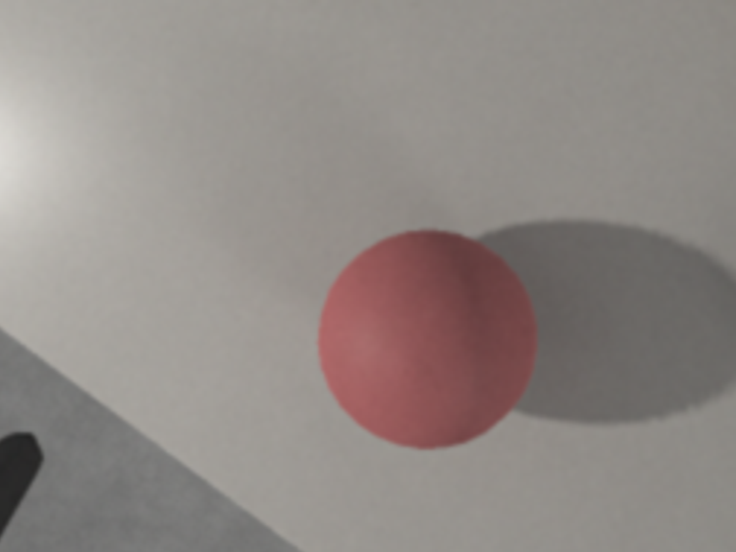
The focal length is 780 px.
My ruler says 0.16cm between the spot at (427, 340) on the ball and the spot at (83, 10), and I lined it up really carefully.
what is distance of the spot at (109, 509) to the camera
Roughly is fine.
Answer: 129cm
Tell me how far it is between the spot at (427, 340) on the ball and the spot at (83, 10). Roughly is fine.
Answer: That 0.16cm doesn't fit this picture. I'd estimate 13cm.
